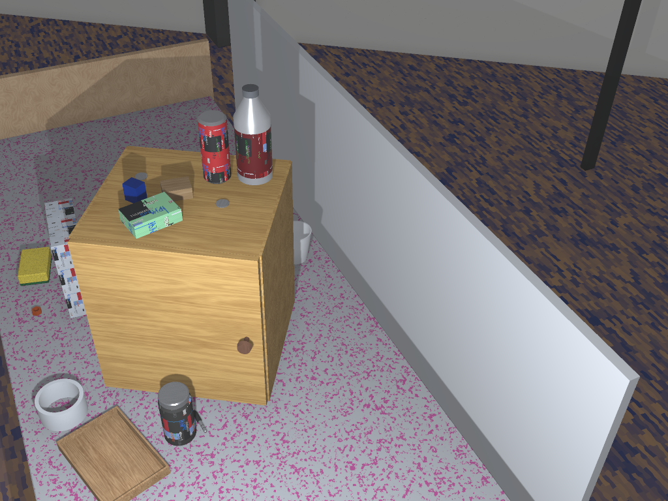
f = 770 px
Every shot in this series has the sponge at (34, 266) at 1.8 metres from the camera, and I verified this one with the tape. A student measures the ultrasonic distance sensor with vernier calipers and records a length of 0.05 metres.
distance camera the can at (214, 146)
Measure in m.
1.4 metres.
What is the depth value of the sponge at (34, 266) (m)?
1.8 metres.
